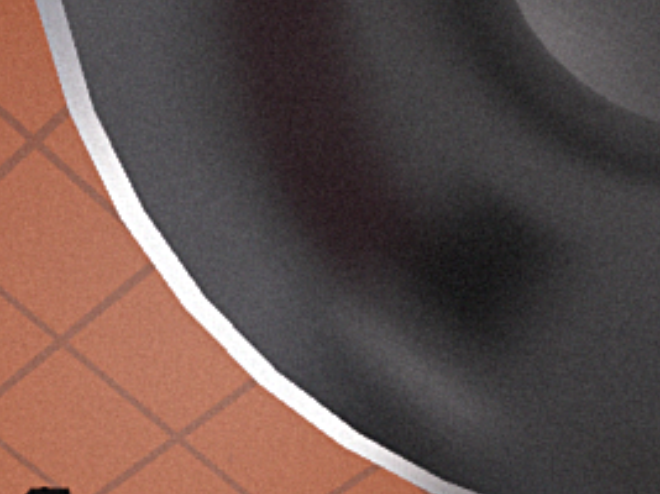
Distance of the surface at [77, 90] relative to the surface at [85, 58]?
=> 0.4 cm
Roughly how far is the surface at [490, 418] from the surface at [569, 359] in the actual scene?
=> 1.6 cm
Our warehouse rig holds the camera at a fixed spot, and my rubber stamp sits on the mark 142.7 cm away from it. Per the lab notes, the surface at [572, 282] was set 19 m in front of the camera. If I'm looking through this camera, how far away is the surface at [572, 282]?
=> Roughly 18.6 cm. The 19 m figure must have the wrong number or unit.
